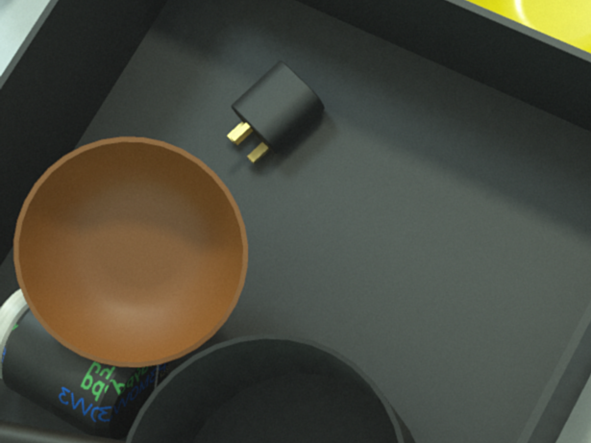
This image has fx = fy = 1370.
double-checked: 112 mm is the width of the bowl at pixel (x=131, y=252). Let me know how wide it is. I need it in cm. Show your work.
True size = 11.2 cm (given)
No estimate is needed, so the answer is 11.2 cm.
